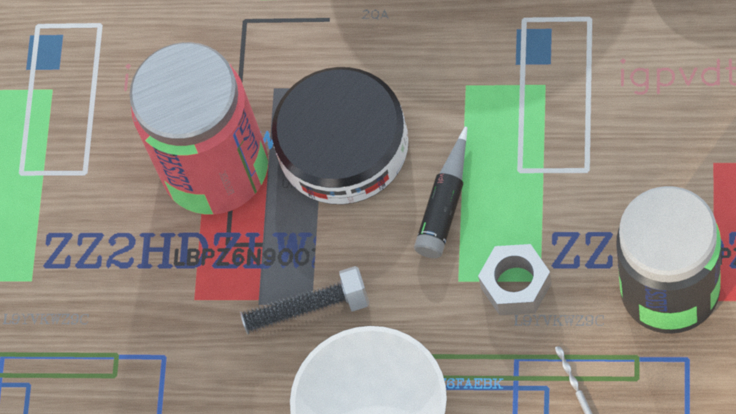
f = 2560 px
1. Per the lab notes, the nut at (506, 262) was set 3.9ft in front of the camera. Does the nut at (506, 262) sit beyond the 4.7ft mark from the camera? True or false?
False.
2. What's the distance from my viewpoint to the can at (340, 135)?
Around 4ft.
